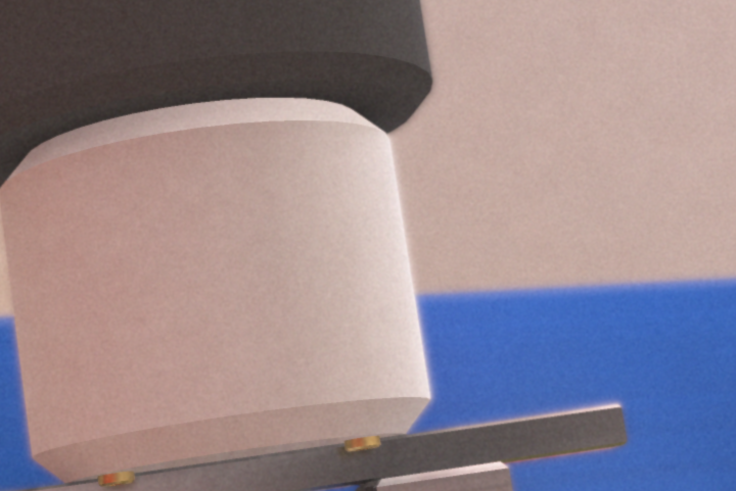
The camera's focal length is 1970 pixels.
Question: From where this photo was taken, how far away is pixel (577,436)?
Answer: Seen from the camera, pixel (577,436) lies at a depth of 11 in.

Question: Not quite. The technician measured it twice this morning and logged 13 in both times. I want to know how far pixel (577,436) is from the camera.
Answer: Pixel (577,436) sits 13 in from the camera.

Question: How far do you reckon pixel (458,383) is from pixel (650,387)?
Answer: The direct distance between pixel (458,383) and pixel (650,387) works out to 7 in.

